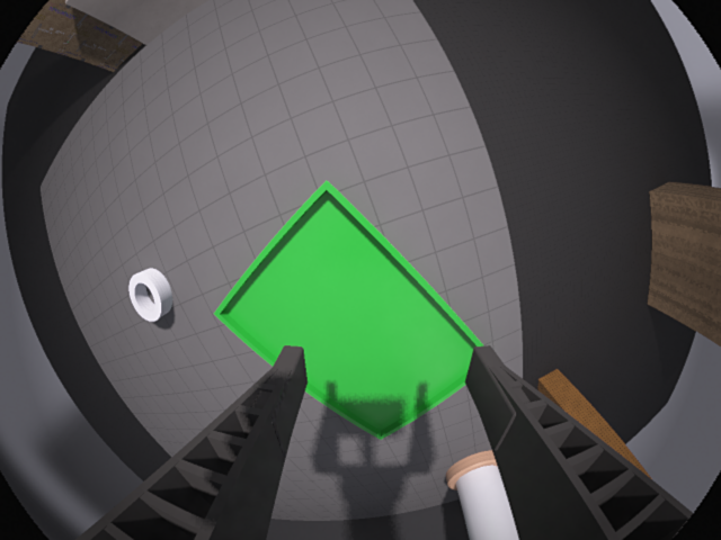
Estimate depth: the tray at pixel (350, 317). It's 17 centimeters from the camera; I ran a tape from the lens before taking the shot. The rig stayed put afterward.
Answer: The answer is 17 centimeters.
